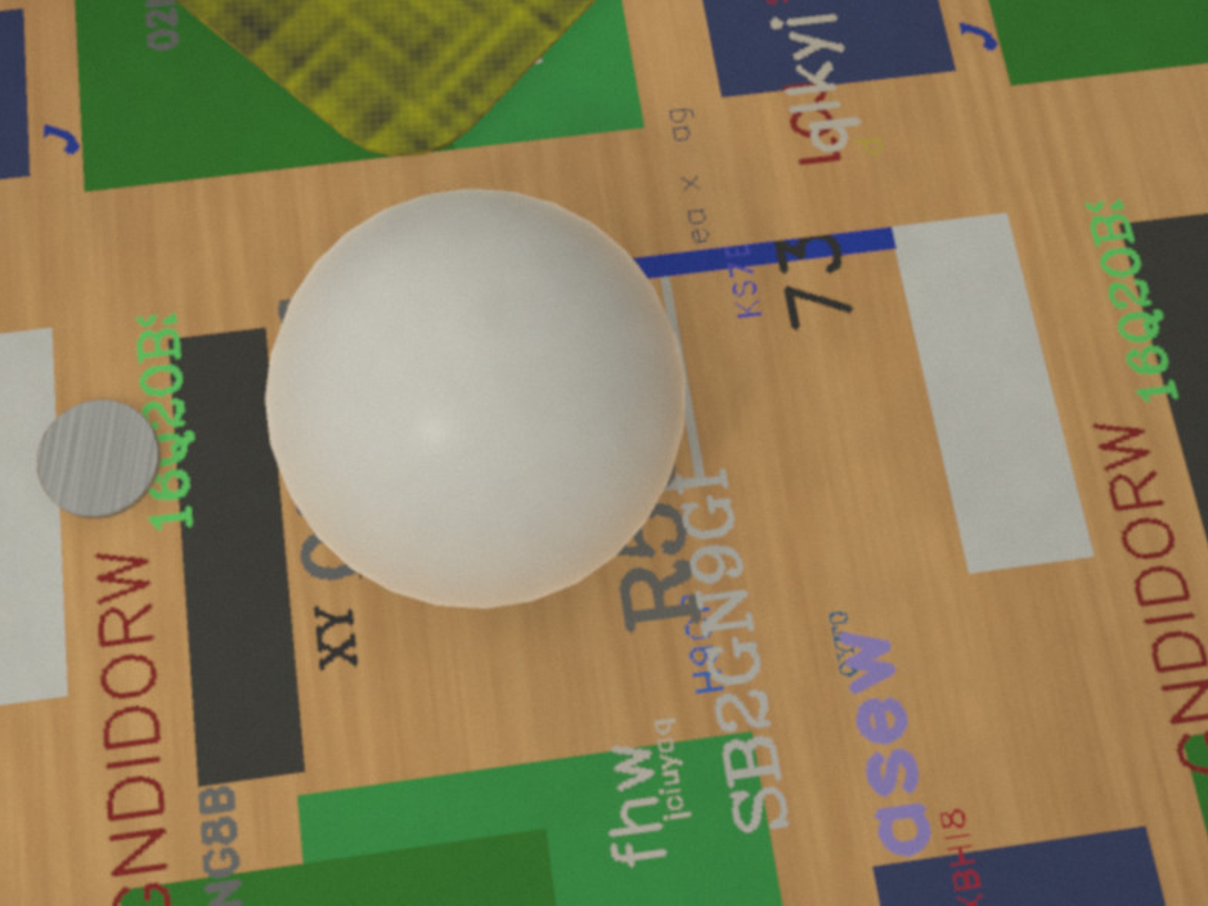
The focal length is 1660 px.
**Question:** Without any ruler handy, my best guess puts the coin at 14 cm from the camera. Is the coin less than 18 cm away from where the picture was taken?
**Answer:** Nope.

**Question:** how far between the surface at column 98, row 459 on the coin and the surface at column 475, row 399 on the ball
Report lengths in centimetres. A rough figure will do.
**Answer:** Approx. 8 cm.

